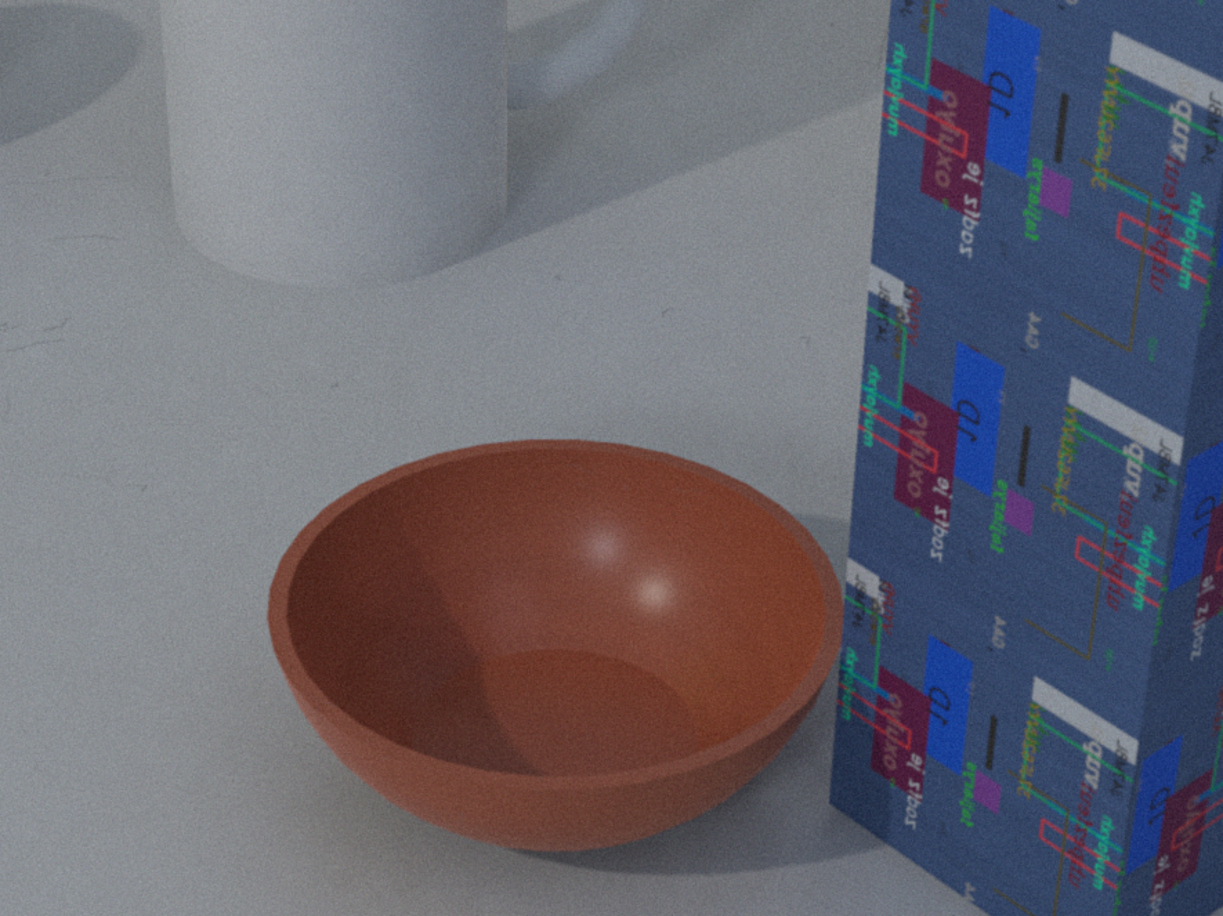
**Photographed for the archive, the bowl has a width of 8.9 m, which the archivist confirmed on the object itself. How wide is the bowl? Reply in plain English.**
8.9 m can't be right. It looks like about 8.9 centimeters.

